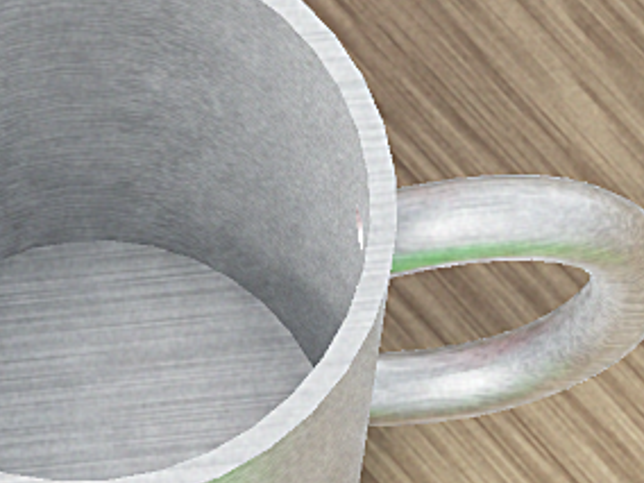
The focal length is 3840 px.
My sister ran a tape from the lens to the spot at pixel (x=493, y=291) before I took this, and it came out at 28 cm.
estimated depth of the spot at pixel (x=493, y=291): 28 cm
